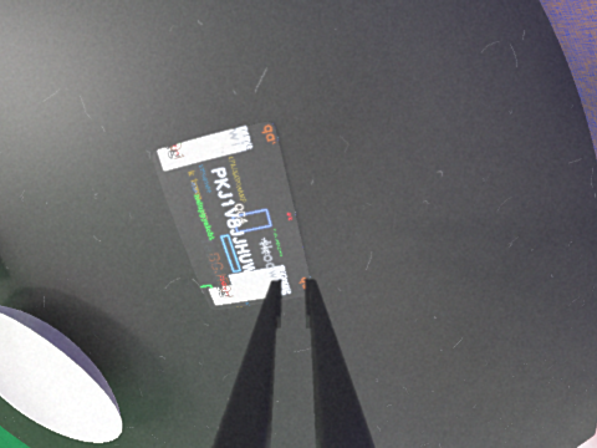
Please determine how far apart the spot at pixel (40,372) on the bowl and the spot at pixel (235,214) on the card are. 222 mm.
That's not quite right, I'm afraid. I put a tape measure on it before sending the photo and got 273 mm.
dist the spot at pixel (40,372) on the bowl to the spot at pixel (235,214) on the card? 273 mm.
